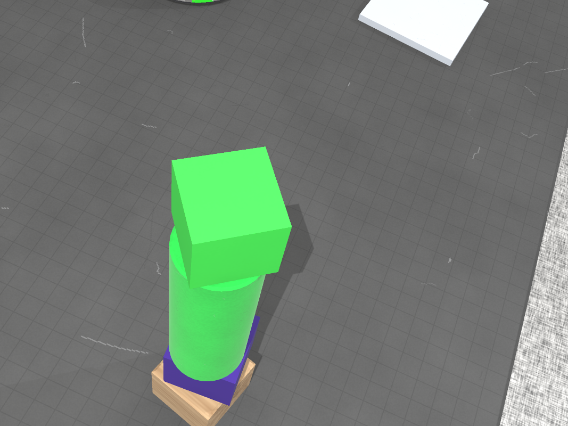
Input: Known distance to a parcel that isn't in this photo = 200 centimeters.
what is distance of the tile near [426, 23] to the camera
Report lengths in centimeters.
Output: 45.7 centimeters.
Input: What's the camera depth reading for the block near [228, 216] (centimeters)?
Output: 17 centimeters.
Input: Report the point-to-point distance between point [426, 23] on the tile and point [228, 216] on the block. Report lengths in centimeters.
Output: 33.1 centimeters.
